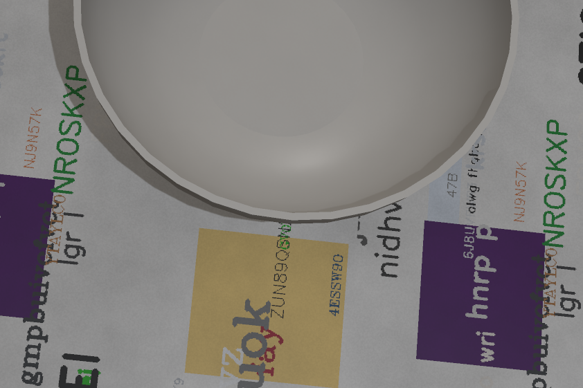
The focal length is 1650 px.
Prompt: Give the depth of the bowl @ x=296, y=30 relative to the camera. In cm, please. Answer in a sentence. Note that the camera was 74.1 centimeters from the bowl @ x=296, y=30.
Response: No need to estimate: it's 74.1 centimeters.

